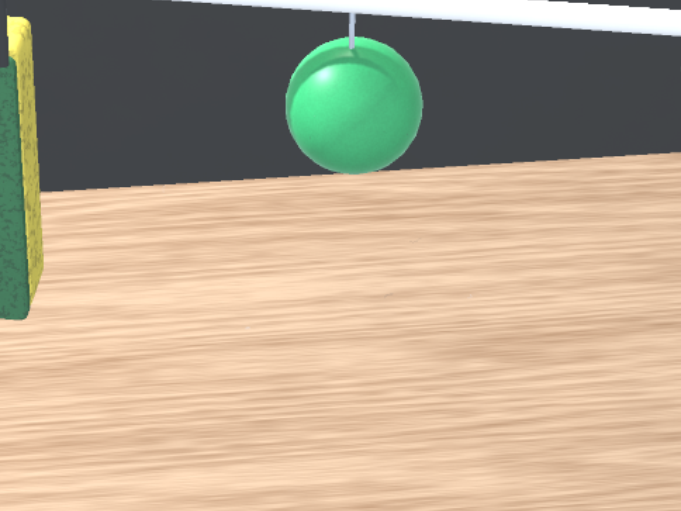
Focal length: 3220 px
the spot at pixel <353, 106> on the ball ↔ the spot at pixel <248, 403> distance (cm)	23.9
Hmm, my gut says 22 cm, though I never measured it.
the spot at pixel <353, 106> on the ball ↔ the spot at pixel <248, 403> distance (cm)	23.9
